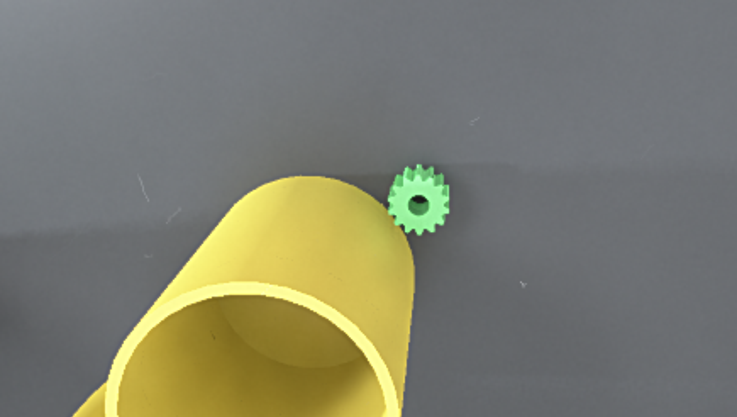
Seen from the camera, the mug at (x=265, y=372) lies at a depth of 35 cm.
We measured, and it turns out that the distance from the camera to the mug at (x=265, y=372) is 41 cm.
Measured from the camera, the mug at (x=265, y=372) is 41 cm away.
